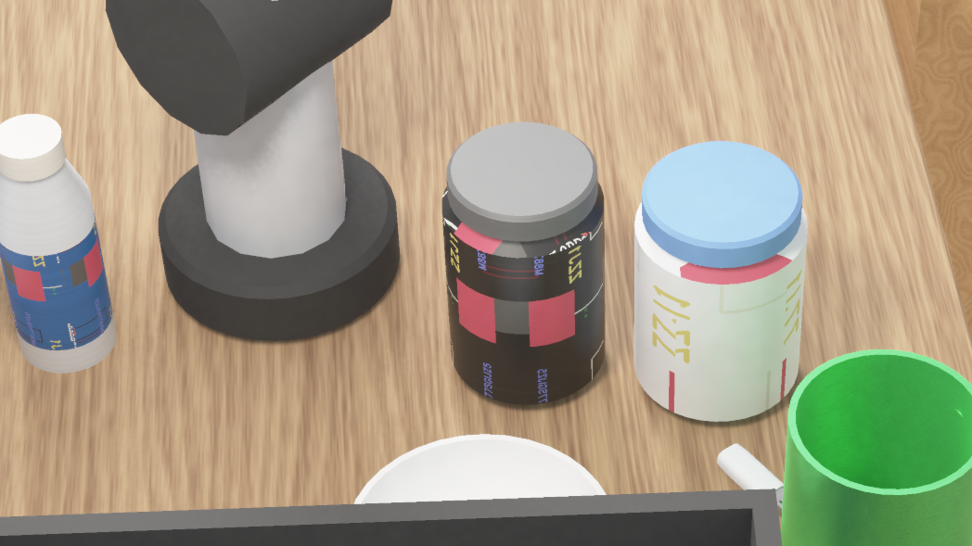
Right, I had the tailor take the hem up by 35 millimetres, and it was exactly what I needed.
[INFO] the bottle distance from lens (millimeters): 1212
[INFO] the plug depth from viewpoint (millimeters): 1206
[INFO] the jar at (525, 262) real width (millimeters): 70
